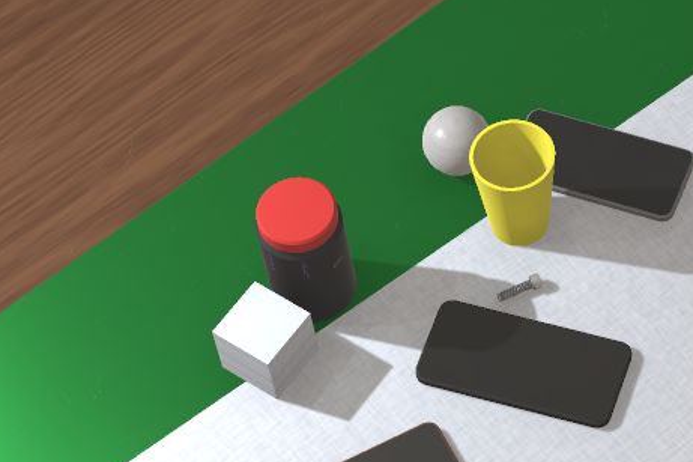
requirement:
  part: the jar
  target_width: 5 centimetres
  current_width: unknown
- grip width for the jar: 7 centimetres
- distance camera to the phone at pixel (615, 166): 241 centimetres
